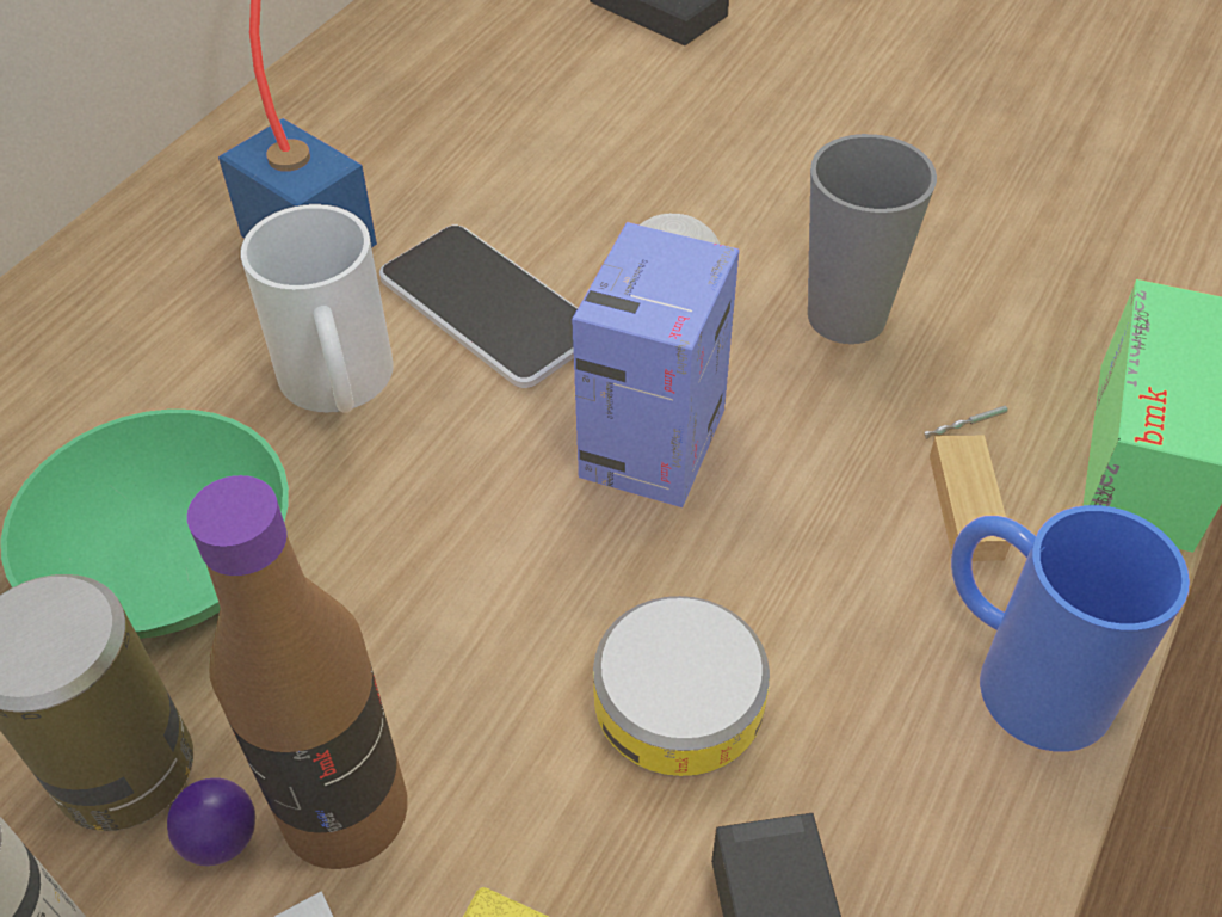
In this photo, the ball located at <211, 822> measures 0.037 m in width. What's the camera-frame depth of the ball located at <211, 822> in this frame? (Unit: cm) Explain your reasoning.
Actual span ≈ 3.7 cm (from the question)
Edges: (167, 821), (254, 821)
Span in pixels = 254 - 167 = 87 px
Focal length ≈ 1300 px
Depth = focal length × actual span / span in pixels = 1300 × 3.7 / 87 = 55.3 cm
